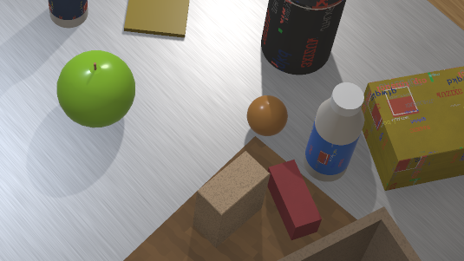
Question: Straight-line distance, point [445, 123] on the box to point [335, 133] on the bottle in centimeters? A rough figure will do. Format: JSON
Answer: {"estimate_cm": 13}

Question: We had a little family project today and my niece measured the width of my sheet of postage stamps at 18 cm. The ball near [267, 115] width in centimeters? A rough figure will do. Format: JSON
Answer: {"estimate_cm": 4}

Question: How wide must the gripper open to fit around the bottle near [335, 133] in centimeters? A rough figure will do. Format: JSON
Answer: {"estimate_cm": 5}

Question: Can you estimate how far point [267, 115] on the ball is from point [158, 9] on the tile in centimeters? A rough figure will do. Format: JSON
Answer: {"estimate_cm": 20}

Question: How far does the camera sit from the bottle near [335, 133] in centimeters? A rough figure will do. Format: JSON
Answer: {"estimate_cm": 93}

